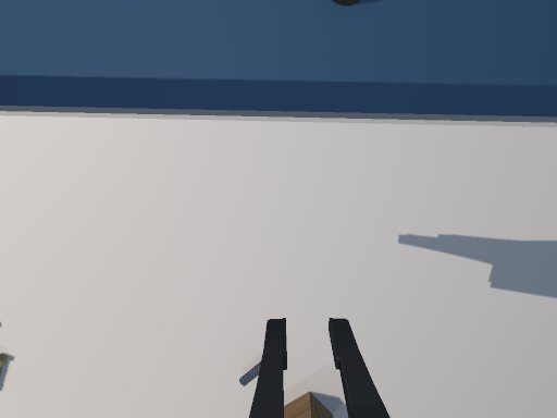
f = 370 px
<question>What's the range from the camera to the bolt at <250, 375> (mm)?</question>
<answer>The camera sees the bolt at <250, 375> at a depth of 241 mm.</answer>
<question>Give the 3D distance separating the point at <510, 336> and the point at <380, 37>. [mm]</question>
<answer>Straight-line distance, the point at <510, 336> to the point at <380, 37>: 639 mm.</answer>
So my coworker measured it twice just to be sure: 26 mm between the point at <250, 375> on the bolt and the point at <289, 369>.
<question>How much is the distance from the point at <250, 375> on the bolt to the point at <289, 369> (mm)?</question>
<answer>In the real scene, the point at <250, 375> on the bolt and the point at <289, 369> are separated by 26 mm, point to point.</answer>
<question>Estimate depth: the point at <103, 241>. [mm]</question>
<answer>The camera depth at the point at <103, 241> is 215 mm.</answer>
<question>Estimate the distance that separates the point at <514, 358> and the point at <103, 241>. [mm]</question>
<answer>The vector from the point at <514, 358> to the point at <103, 241> has a length of 263 mm.</answer>
